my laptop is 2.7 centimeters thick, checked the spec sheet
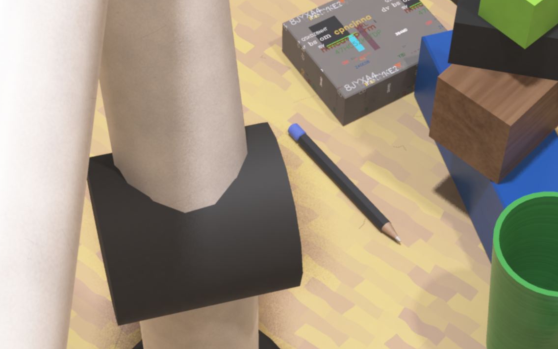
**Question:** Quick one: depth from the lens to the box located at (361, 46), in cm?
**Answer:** It's about 92 centimeters away.

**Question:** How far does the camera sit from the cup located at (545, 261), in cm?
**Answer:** About 79 centimeters.

